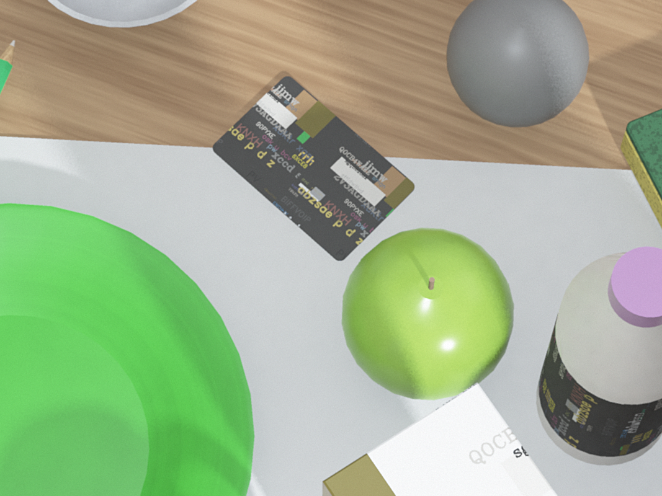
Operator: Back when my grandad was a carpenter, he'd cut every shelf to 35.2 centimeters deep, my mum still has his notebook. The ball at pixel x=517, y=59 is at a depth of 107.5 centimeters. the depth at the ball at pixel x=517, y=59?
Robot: 107.5 centimeters.
